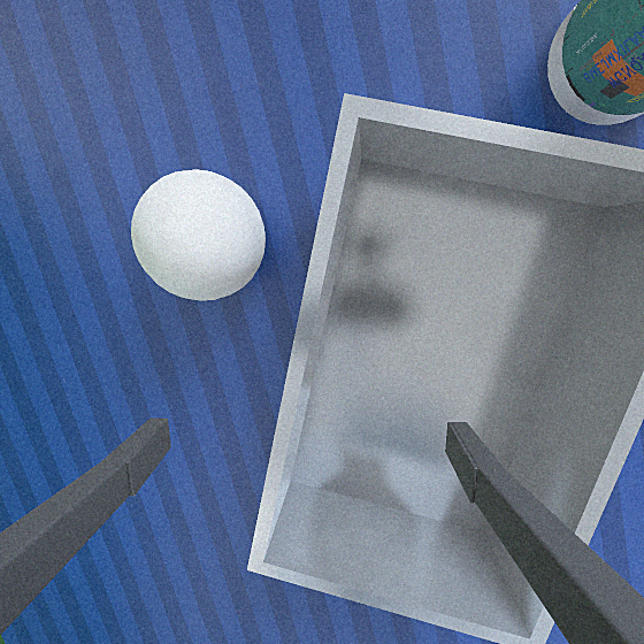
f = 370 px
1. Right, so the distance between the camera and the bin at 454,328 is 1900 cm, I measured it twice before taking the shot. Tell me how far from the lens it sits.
That 1900 cm doesn't fit this picture. I'd estimate 22.1 cm.
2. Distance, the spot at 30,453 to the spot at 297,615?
approx. 23.4 cm
